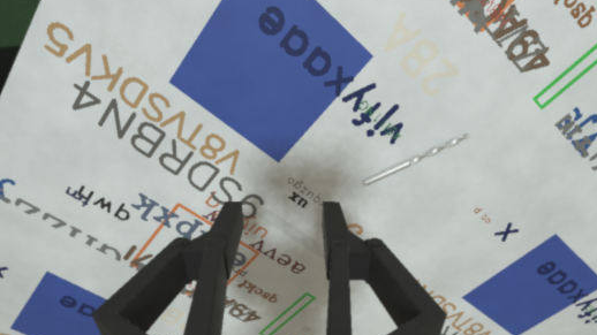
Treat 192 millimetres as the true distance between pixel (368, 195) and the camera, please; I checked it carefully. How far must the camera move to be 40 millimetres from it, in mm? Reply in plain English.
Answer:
Going by the figure you gave, it's 152 millimetres.
